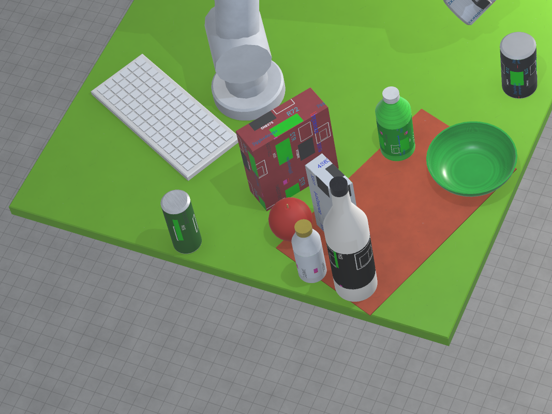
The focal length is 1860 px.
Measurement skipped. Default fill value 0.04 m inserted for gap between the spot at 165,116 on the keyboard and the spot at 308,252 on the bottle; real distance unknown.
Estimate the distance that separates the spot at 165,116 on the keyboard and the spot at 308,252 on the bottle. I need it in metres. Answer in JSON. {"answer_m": 0.49}
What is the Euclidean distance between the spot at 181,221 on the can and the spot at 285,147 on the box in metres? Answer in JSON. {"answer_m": 0.23}
